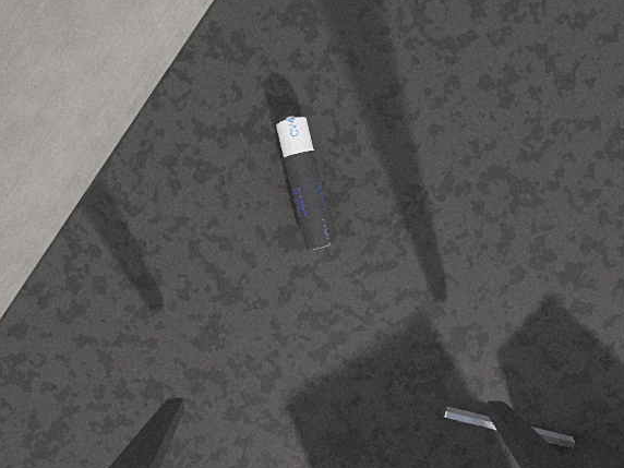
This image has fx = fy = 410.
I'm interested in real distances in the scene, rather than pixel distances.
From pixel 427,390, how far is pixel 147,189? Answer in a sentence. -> The direct distance between pixel 427,390 and pixel 147,189 works out to 12.6 cm.
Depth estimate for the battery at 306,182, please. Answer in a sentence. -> In camera coordinates, the battery at 306,182 has a depth of 13.7 cm.
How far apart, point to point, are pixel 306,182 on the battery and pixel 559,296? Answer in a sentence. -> The Euclidean distance from pixel 306,182 on the battery to pixel 559,296 measures 10.3 cm.
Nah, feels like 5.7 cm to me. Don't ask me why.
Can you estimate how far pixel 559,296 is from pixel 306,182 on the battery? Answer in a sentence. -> The segment joining pixel 306,182 on the battery and pixel 559,296 has a length of 10.3 cm.
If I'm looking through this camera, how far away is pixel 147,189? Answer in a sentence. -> The camera is separated from pixel 147,189 by 14.5 cm.
